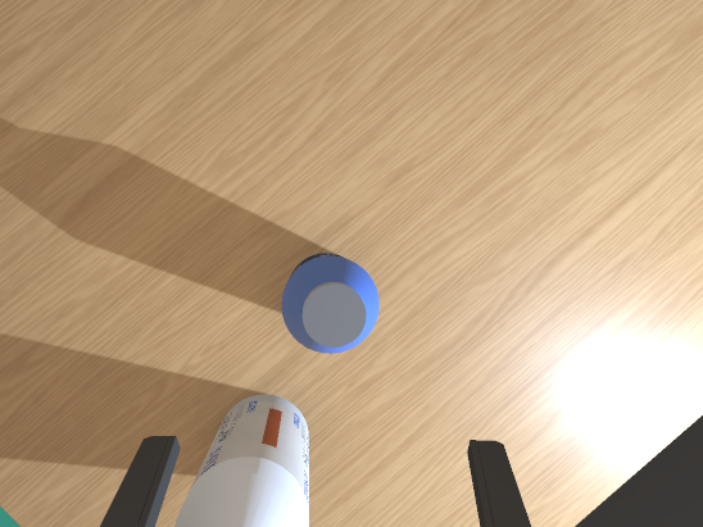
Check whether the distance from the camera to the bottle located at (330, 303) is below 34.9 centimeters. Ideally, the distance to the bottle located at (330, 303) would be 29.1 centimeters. Yes.
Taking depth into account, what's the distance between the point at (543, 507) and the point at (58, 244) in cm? It's about 40.5 centimeters.
